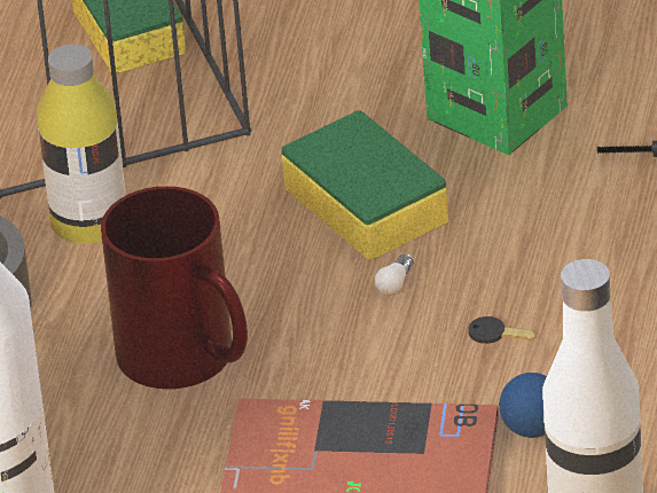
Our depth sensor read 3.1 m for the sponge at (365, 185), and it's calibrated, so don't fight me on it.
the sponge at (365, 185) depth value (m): 3.1
